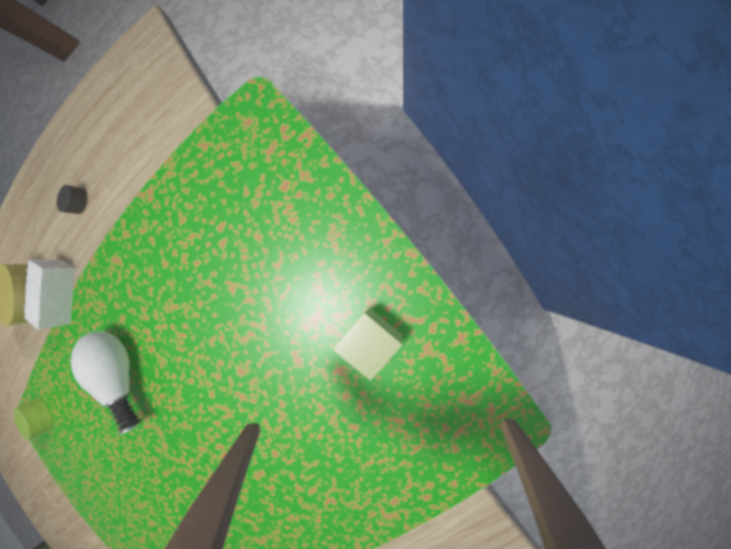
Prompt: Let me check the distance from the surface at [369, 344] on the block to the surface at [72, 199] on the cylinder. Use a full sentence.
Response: The 3D distance between the surface at [369, 344] on the block and the surface at [72, 199] on the cylinder comes to 0.281 m.

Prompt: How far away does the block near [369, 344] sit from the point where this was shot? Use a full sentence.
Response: The camera is separated from the block near [369, 344] by 0.187 m.

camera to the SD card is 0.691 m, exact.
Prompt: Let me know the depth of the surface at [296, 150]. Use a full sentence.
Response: The distance between the lens and the surface at [296, 150] is 0.216 m.

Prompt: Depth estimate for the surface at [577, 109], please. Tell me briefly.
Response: The depth of the surface at [577, 109] is 0.308 m.

